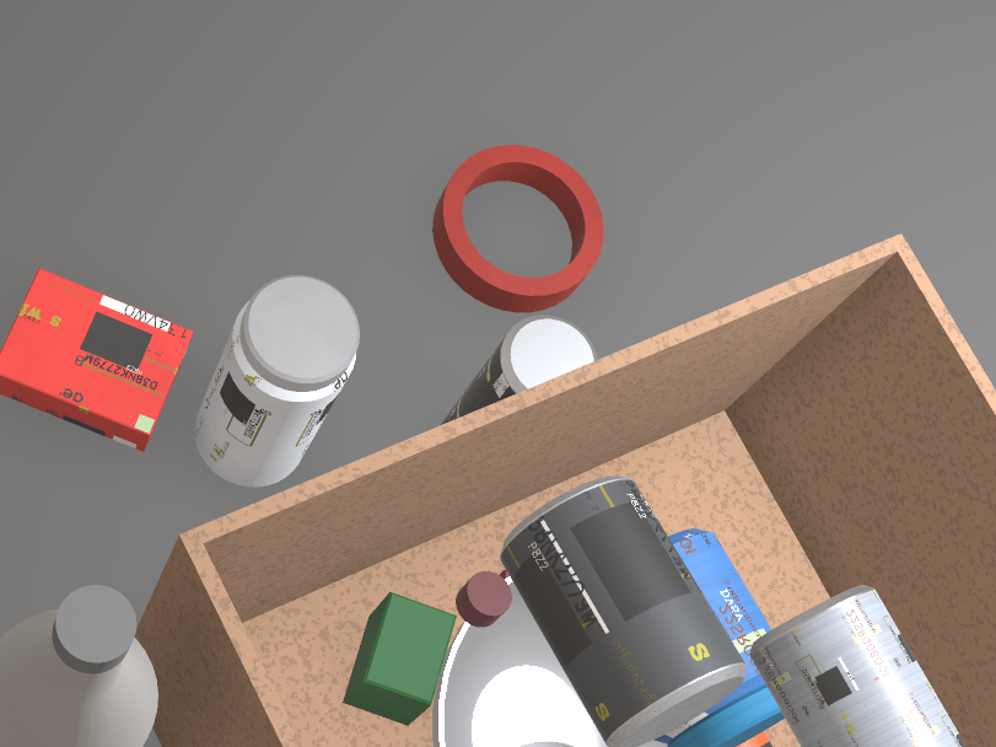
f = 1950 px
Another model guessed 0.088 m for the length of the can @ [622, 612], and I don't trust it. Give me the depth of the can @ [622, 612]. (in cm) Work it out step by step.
Physical size ≈ 12.0 cm
Endpoints: (553, 499), (686, 721)
Size in the image = sqrt((686 - 553)^2 + (721 - 499)^2) = 259 px
Distance = focal length * physical size / size in the image = 1950 * 12.0 / 259 = 90.3 cm
